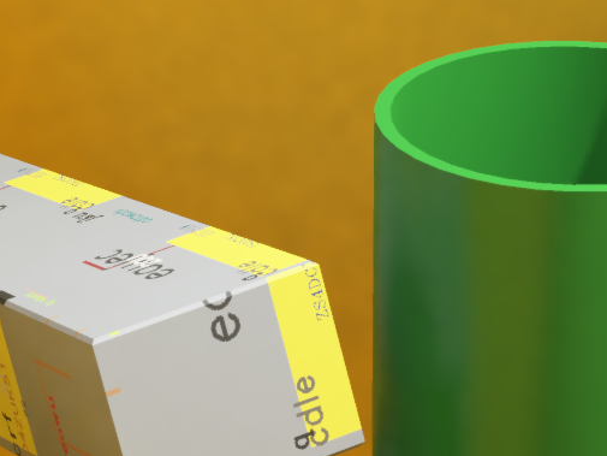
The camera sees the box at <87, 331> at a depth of 73 cm.
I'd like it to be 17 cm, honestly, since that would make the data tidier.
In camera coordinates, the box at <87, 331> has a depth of 73 cm.
